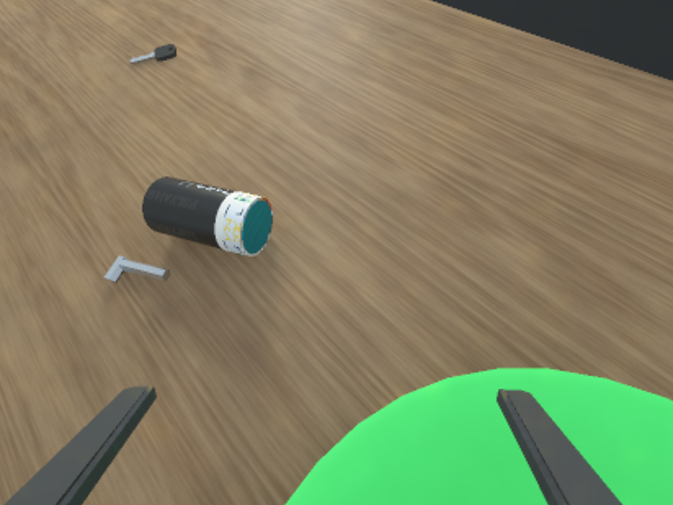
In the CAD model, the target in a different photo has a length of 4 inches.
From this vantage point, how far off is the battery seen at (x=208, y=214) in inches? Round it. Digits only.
7

